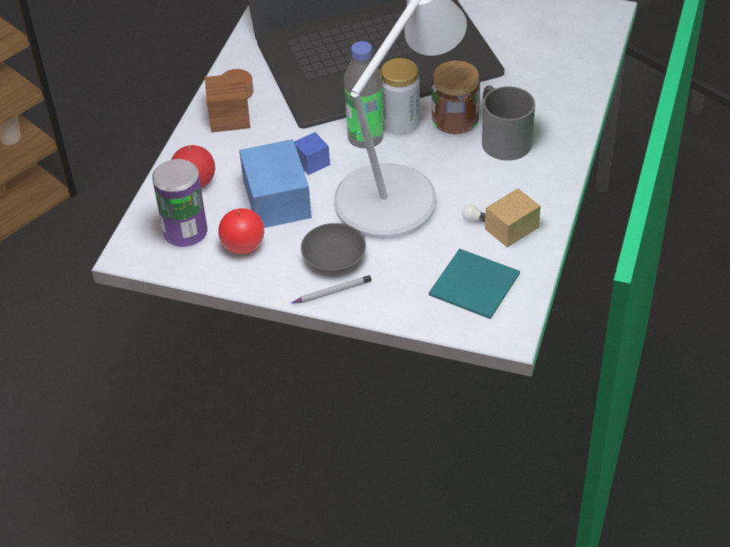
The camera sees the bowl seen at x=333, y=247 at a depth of 2.03 m.
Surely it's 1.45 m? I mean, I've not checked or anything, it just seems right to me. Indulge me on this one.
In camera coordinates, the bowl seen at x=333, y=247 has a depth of 2.03 m.
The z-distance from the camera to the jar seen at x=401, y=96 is 2.13 m.
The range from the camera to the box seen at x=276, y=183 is 2.03 m.
